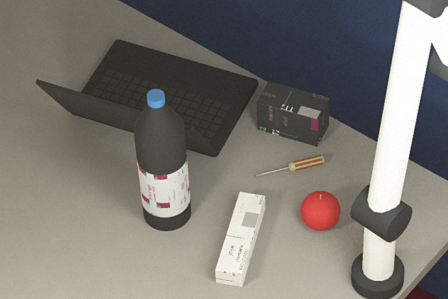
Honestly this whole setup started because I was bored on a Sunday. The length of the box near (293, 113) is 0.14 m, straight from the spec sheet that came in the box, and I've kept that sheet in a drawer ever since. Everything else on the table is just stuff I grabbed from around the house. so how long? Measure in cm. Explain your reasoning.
Actual span = 14.0 cm (from the question)
So the length is 14.0 cm.
